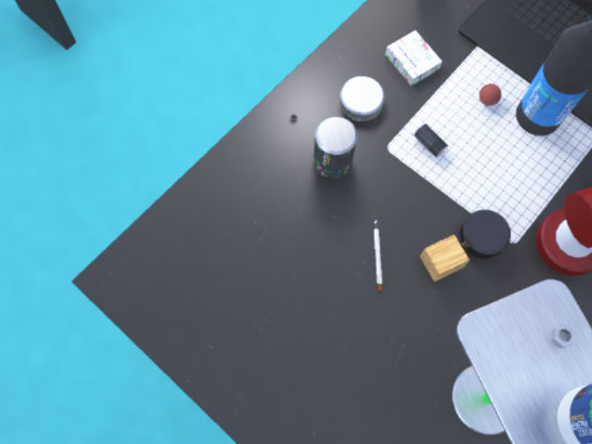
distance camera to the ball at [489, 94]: 131 centimetres.
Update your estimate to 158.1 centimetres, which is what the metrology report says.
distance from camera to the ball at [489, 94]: 158.1 centimetres.
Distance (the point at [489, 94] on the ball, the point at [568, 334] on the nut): 69.2 centimetres.
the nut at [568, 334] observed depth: 107.2 centimetres.
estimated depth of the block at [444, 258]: 143.4 centimetres.
